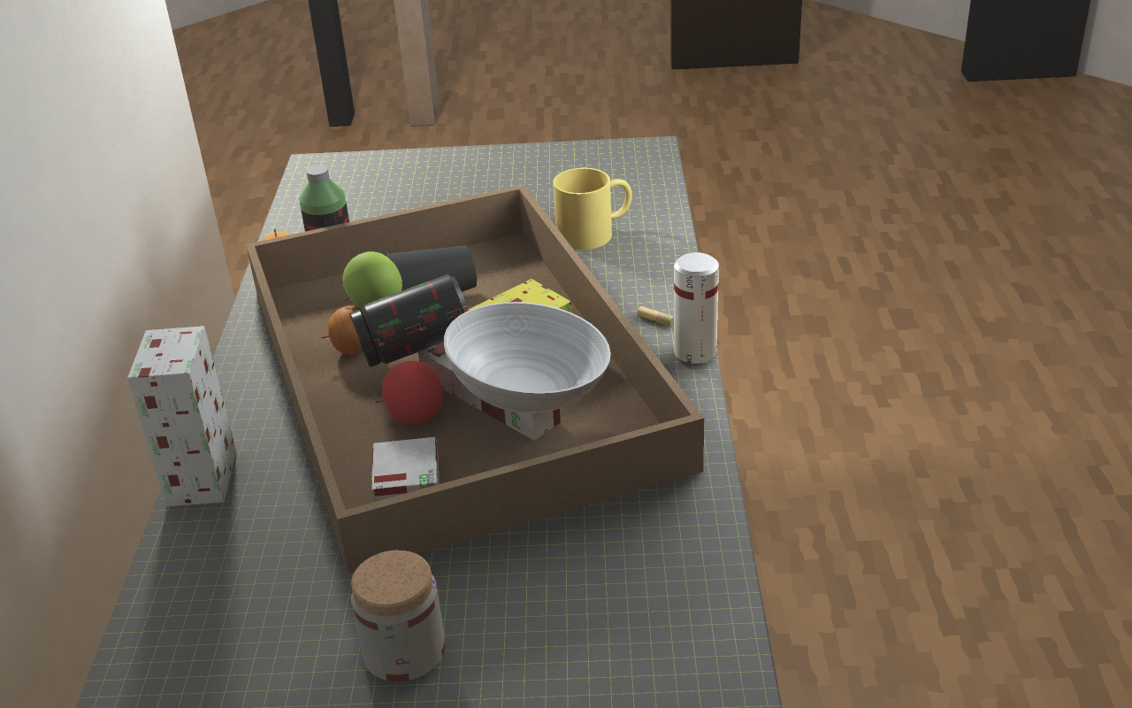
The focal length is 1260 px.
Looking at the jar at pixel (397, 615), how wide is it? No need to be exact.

8cm

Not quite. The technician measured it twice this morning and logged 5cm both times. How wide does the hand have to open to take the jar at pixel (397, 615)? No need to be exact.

5cm

